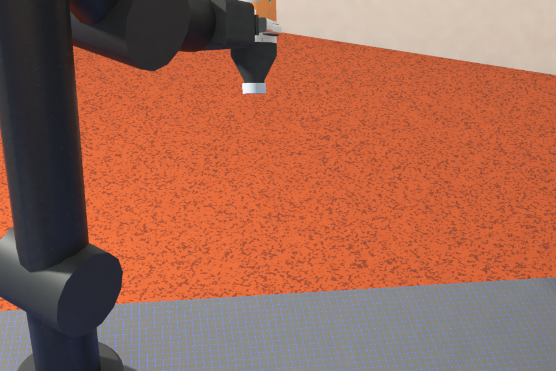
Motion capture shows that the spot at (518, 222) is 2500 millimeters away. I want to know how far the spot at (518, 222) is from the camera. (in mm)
2500 millimeters

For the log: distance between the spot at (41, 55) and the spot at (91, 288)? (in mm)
about 263 millimeters

